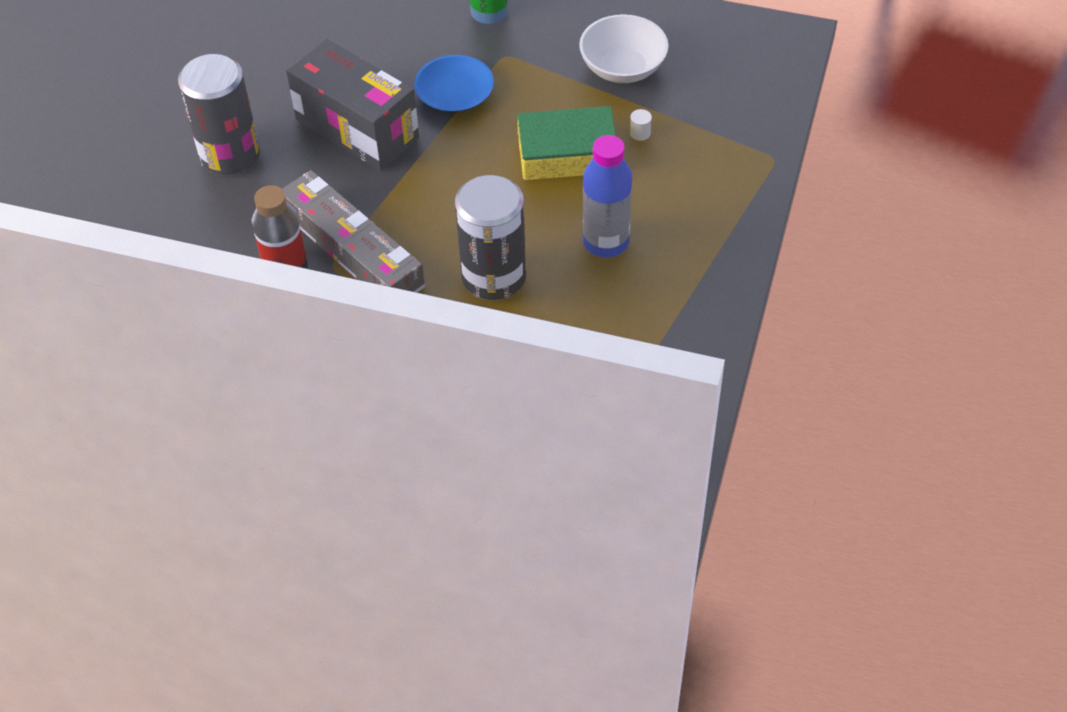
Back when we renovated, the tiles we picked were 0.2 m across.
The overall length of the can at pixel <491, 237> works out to 0.13 m.
